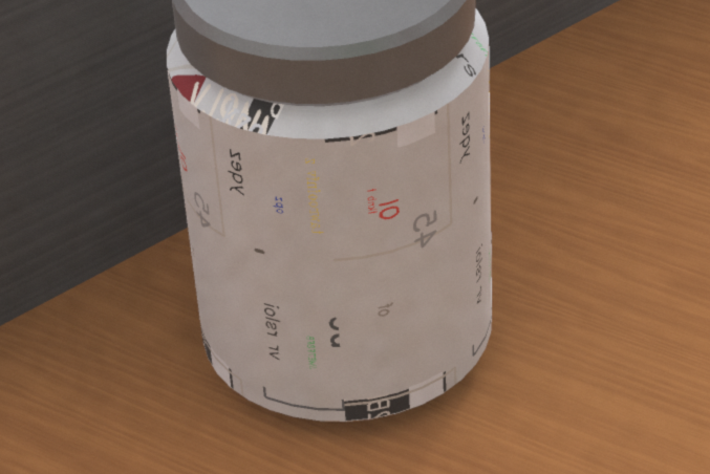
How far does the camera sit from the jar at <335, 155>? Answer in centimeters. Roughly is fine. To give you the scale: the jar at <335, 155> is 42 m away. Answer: Roughly 42 cm. The 42 m figure must have the wrong number or unit.
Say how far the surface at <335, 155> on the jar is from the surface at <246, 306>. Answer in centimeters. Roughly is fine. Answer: 5 cm.
